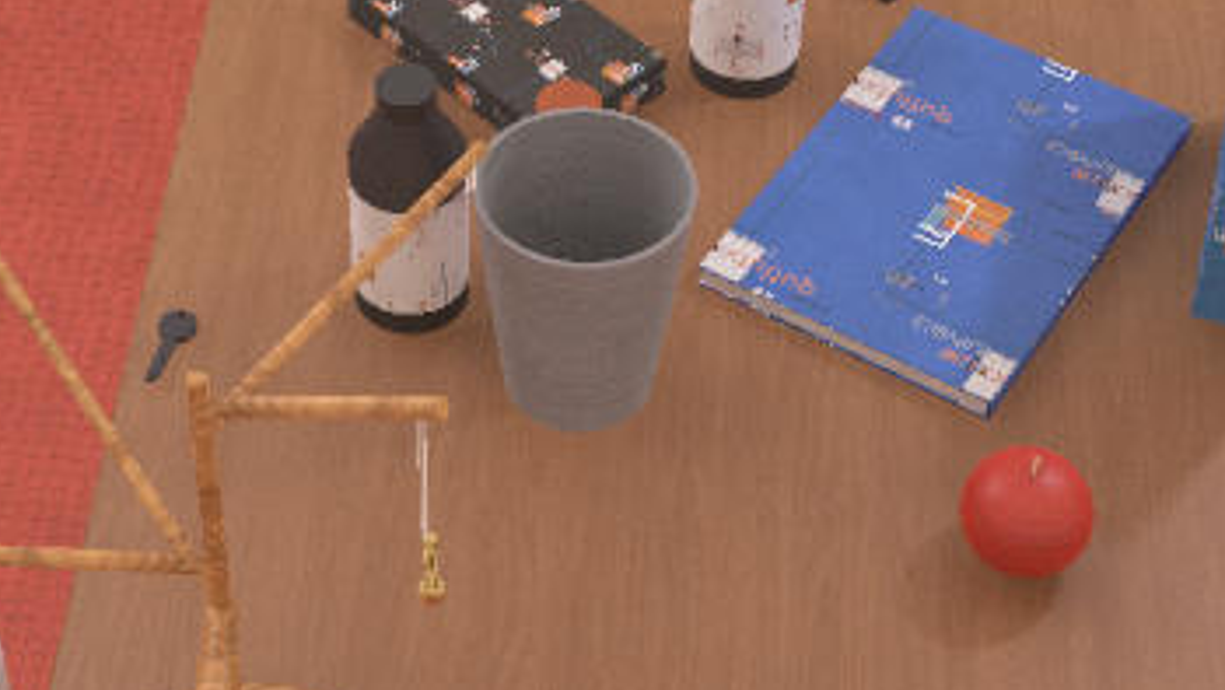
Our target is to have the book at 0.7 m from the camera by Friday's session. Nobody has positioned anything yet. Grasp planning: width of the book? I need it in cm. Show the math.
Depth ≈ 144.2 cm
Edges: (826, 116), (1075, 292)
Apparent size = √((1075 − 826)² + (292 − 116)²) = 305 px
Focal length ≈ 2810 px
Physical size = depth × apparent size ÷ focal length = 144.2 × 305 ÷ 2810 = 15.7 cm
